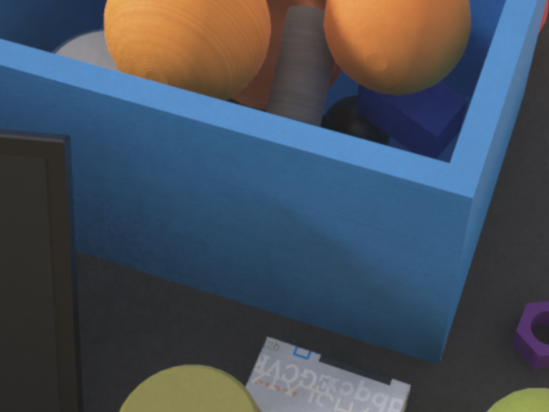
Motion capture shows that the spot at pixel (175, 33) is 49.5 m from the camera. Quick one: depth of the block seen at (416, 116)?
57.6 centimetres
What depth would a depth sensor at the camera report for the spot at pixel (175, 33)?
Roughly 49.5 centimetres. The 49.5 m figure must have the wrong number or unit.
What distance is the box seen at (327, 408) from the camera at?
55 centimetres
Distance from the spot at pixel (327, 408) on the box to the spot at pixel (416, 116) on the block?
16.4 centimetres
